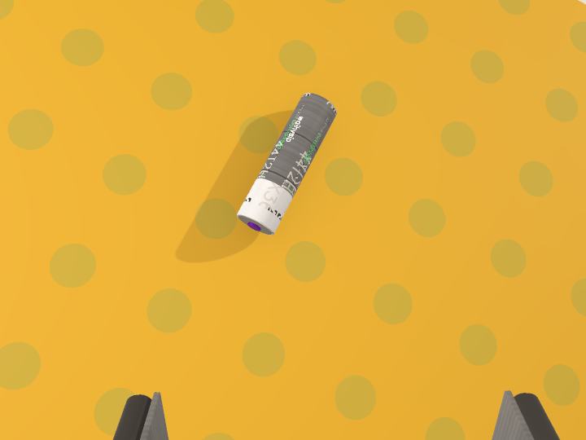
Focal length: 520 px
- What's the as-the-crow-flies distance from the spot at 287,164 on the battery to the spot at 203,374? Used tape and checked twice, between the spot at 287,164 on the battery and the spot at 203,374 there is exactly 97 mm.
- 97 mm
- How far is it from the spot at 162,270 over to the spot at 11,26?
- 131 mm
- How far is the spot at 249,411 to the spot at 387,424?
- 62 mm
